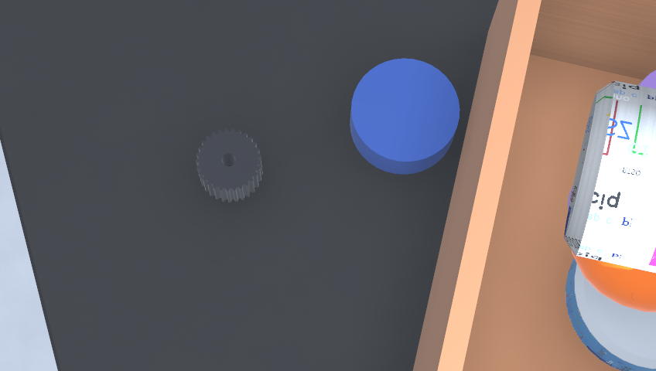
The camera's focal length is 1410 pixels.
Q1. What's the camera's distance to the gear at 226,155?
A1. 75.7 cm

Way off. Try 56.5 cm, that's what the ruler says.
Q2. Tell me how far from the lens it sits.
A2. 56.5 cm

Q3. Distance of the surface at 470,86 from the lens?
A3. 59 cm

